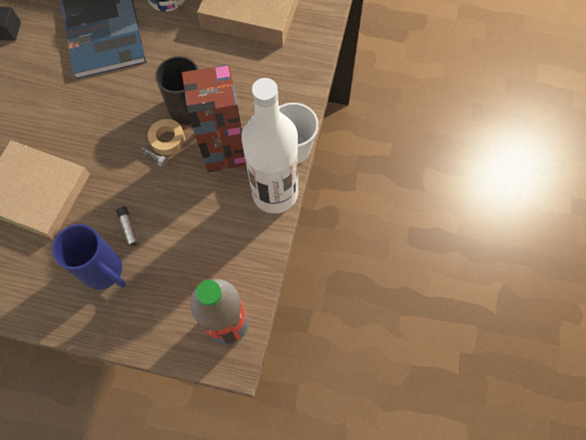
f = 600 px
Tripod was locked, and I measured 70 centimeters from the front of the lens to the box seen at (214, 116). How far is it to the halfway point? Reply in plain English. That comes to 35 centimeters.
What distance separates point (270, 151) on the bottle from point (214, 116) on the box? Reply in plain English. 9.5 centimeters
